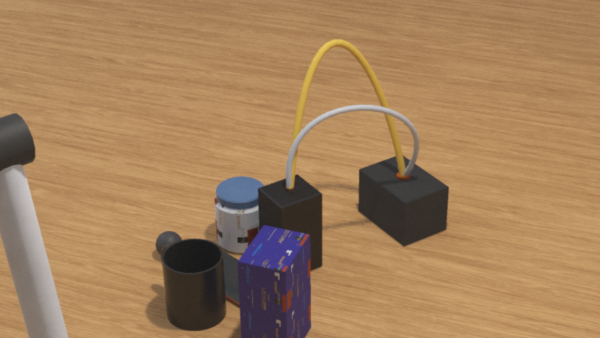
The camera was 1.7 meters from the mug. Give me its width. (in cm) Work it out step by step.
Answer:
Distance from the camera = 170.0 cm, as given
Endpoints: (164, 286), (224, 282)
Size in pixels = √((224 − 164)² + (286 − 282)²) = 60 px
Focal length ≈ 1190 px
Physical size = distance from the camera × size in pixels ÷ focal length = 170.0 × 60 ÷ 1190 = 8.6 cm
